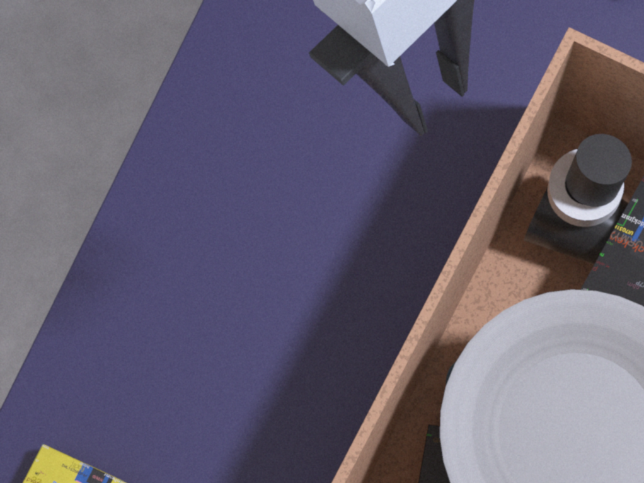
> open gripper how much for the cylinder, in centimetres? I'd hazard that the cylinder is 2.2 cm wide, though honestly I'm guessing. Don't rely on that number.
3.9
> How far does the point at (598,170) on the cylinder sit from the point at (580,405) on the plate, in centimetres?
16.6
